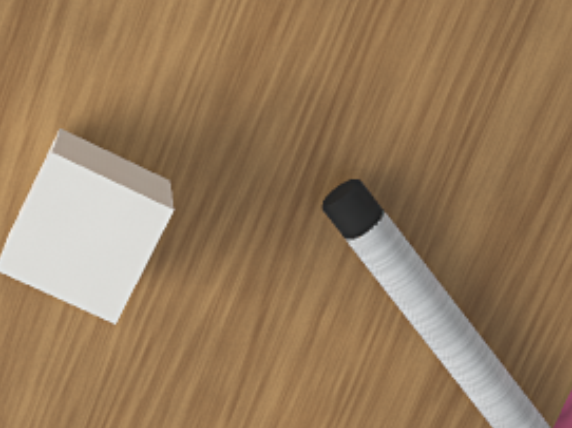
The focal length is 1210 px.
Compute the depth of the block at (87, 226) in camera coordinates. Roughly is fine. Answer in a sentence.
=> Relative to the camera, the block at (87, 226) sits at a depth of 0.3 meters.
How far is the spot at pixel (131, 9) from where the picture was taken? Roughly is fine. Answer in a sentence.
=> The spot at pixel (131, 9) is at a depth of 0.32 meters.
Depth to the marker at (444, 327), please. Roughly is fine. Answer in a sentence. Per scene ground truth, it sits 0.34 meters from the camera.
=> The range from the camera to the marker at (444, 327) is 0.34 meters.
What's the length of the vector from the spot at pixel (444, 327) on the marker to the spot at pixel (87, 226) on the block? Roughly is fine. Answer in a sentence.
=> As the crow flies, the spot at pixel (444, 327) on the marker to the spot at pixel (87, 226) on the block is 0.11 meters.
